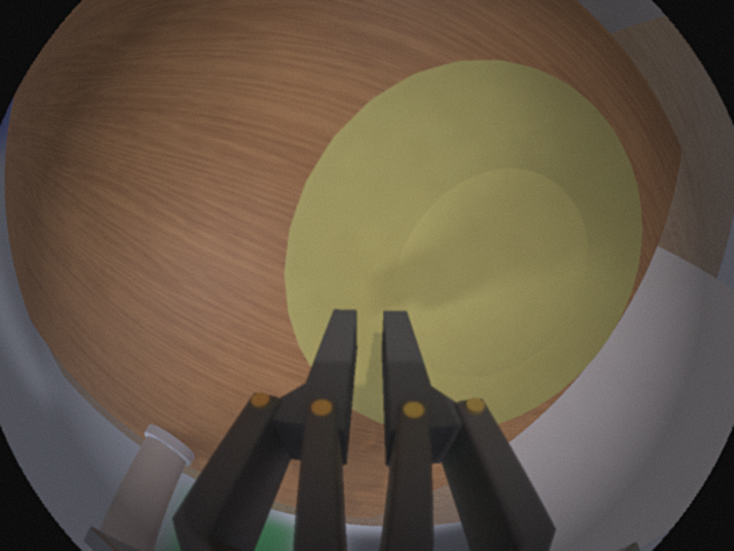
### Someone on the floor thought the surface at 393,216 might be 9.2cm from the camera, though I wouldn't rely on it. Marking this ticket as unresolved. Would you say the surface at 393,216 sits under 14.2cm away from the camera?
Yes

